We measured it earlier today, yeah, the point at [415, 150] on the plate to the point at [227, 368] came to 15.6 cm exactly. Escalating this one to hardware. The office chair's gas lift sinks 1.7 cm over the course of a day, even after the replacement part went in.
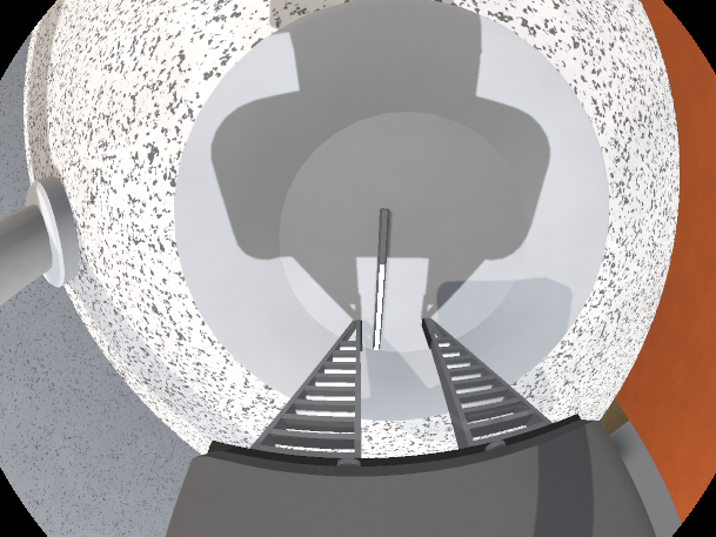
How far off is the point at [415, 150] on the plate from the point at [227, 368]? 15.6 cm
